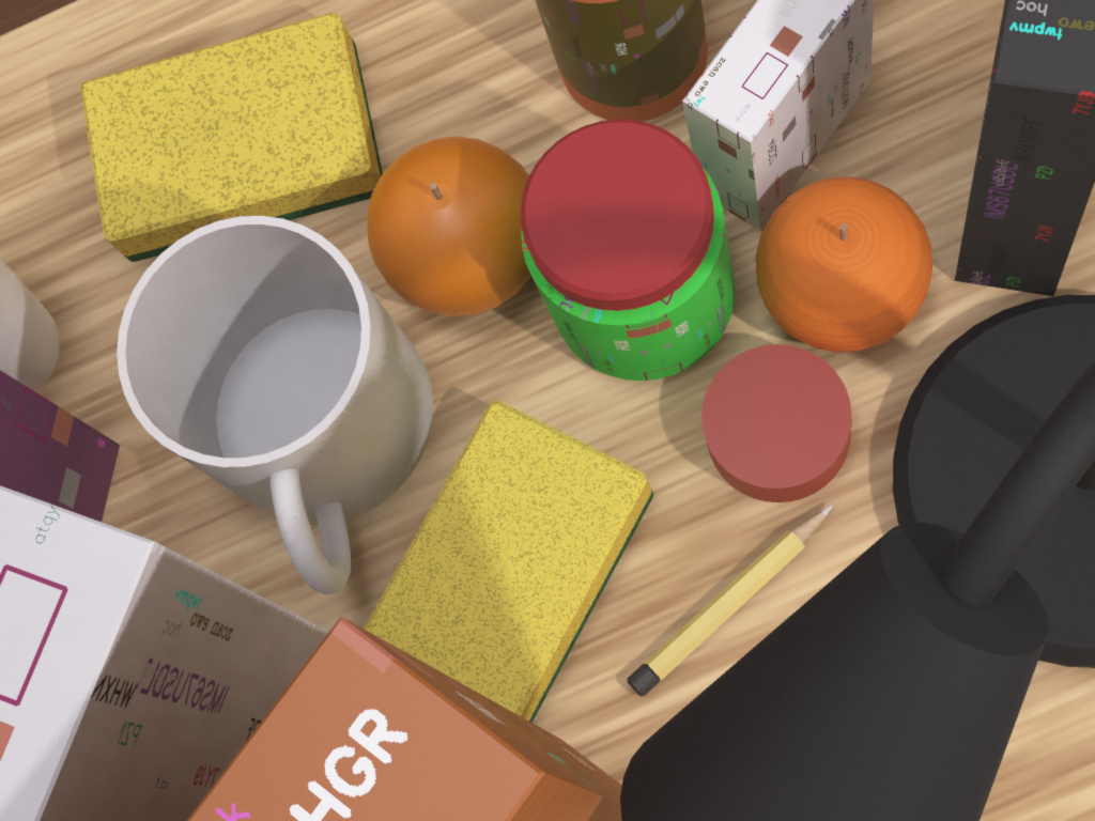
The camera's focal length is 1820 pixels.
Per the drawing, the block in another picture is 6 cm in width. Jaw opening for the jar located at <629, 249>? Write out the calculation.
Depth ≈ 61.2 cm
Opposite edges: (541, 293), (720, 204)
Size in the image = √((720 - 541)² + (293 - 204)²) = 200 px
True size = depth · size in the image / focal length = 61.2 · 200 / 1820 = 6.7 cm
